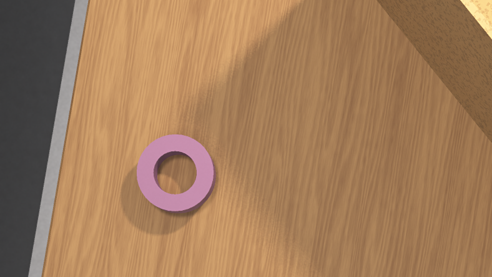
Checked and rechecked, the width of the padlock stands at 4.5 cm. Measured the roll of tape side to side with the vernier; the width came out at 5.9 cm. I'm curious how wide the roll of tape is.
5.9 cm wide.
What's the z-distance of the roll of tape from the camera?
It's 77.7 cm away.
